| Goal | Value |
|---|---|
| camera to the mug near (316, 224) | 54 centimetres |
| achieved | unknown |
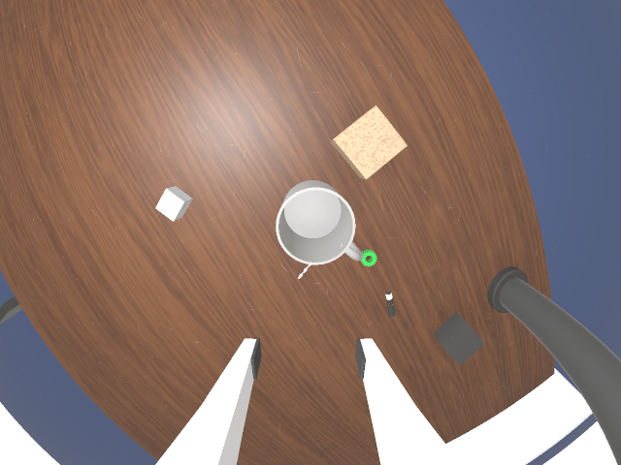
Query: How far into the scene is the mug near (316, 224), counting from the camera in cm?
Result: 43 centimetres.
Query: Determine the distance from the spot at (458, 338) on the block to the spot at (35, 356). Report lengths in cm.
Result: 283 centimetres.
